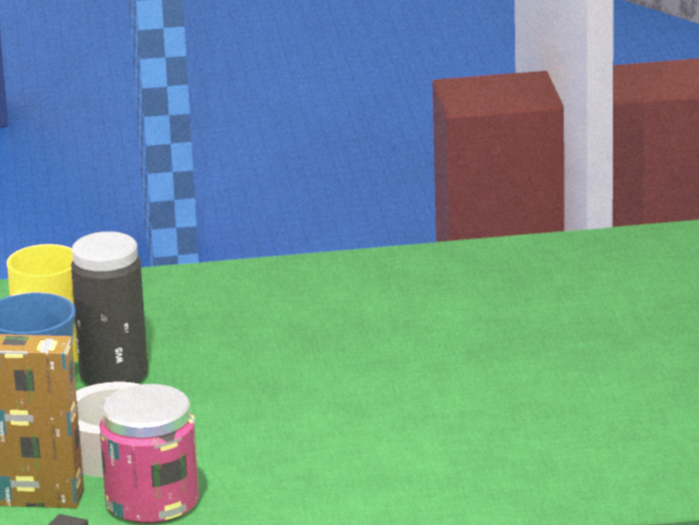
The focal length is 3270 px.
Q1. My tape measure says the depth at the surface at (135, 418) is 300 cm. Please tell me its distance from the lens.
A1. 300 cm

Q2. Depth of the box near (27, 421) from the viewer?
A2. about 303 cm

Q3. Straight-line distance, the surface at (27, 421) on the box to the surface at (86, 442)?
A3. about 9 cm

